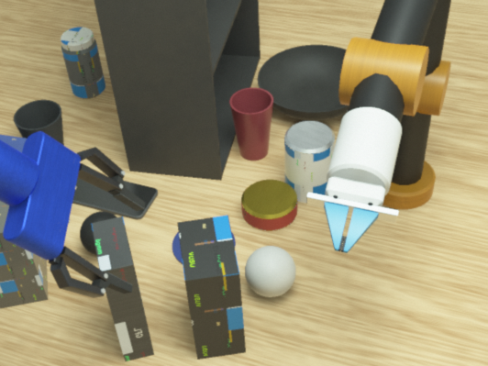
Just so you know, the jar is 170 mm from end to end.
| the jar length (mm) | 170 |
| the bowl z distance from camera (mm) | 1820 |
